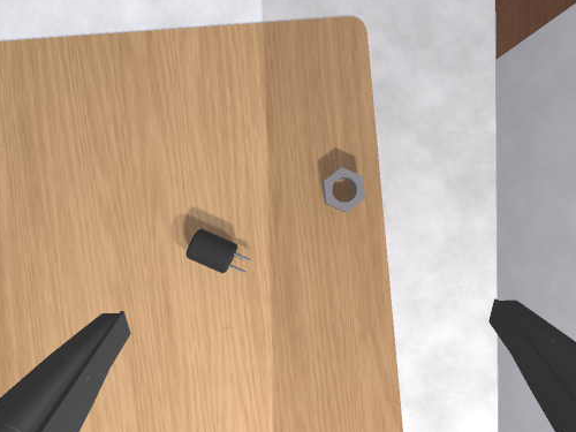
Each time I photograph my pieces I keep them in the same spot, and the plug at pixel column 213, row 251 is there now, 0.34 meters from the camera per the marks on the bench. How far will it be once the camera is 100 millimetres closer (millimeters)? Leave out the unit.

240

